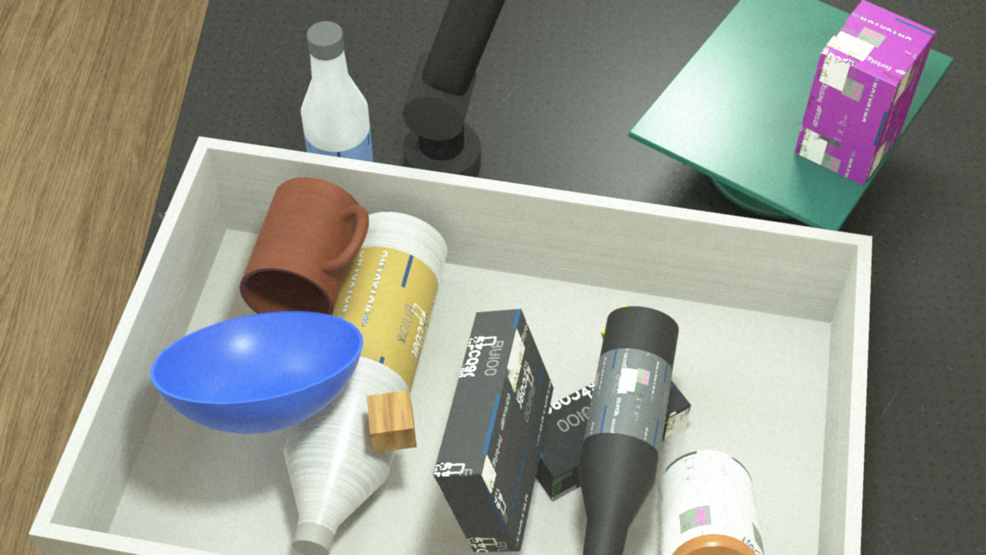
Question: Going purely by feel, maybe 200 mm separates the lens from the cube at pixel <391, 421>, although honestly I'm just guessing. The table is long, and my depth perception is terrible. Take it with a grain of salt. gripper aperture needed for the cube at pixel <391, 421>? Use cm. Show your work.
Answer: Distance ≈ 108.3 cm
Edge pixels: (369, 424), (412, 418)
Apparent size = √((412 - 369)² + (424 - 418)²) = 43 px
Focal length ≈ 1390 px
Actual size = distance · apparent size / focal length = 108.3 · 43 / 1390 = 3.4 cm
